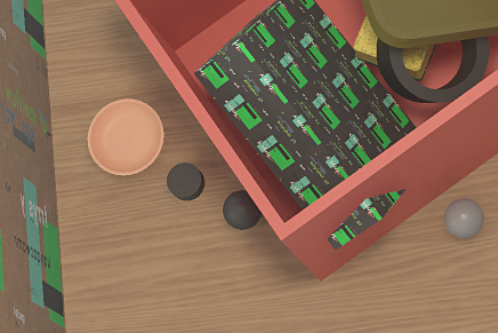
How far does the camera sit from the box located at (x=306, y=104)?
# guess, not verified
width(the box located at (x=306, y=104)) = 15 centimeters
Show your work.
Actual size ~ 17.3 cm
Endpoints: (246, 27), (359, 169)
Apparent size = sqrt((359 - 246)**2 + (169 - 27)**2) = 181 px
Focal length ~ 2640 px
Depth = focal length * actual size / apparent size = 2640 * 17.3 / 181 = 252.3 cm
